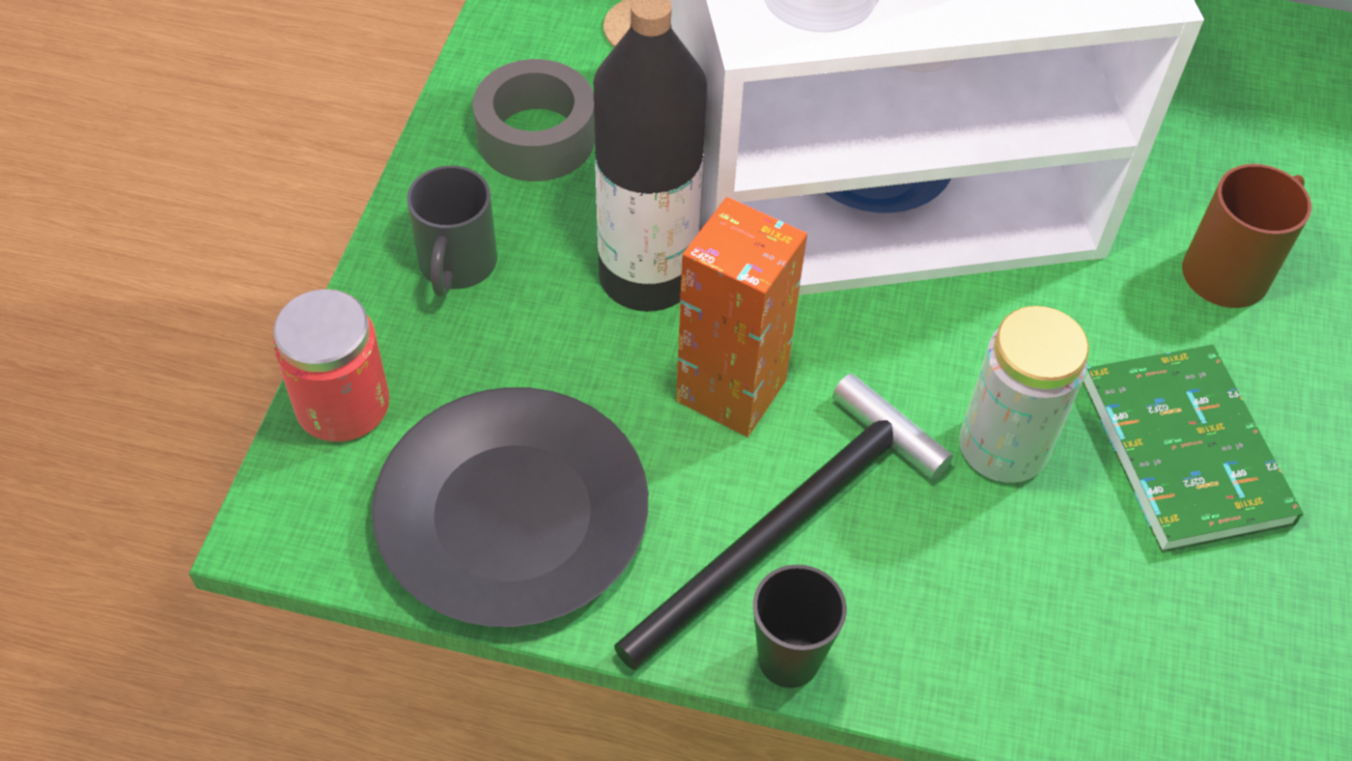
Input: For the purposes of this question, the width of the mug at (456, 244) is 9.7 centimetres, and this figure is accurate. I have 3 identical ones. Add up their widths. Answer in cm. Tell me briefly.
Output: It works out to 29.1 cm.
